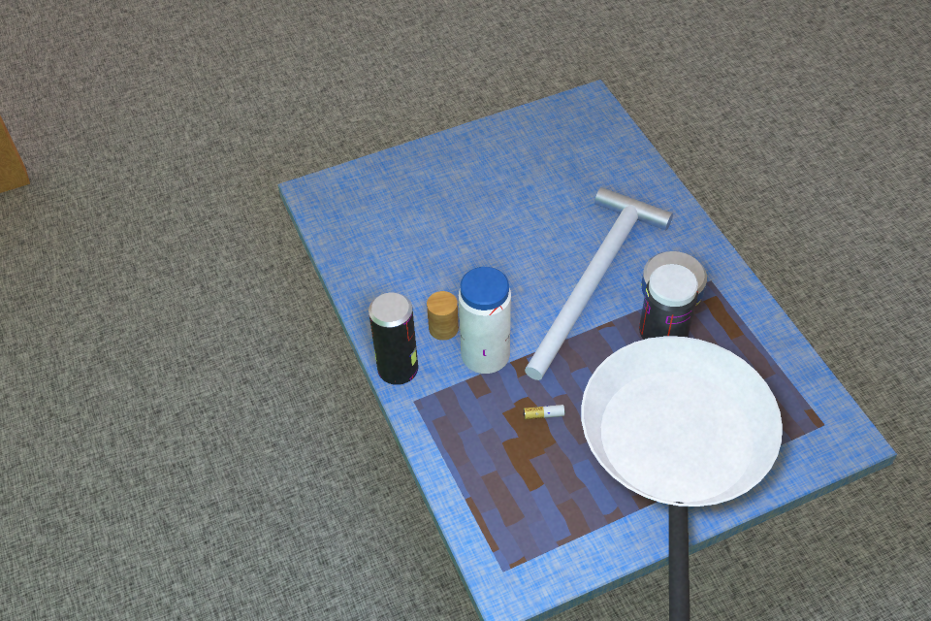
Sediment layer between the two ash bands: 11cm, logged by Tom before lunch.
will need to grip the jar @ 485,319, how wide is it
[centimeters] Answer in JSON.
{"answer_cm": 6}
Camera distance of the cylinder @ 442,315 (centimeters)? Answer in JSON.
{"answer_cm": 141}
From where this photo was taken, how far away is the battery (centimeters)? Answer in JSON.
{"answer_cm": 137}
